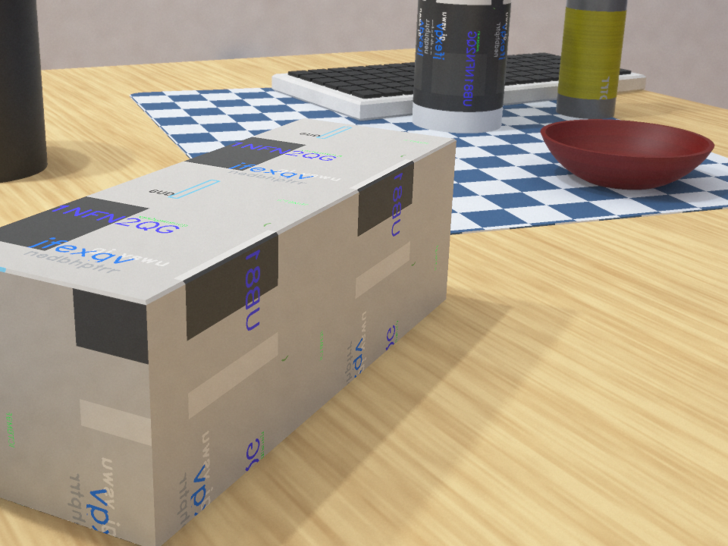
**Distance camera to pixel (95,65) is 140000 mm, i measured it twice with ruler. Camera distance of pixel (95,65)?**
140000 mm can't be right. It looks like about 3032 mm.

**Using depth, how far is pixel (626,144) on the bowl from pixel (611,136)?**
11 mm.

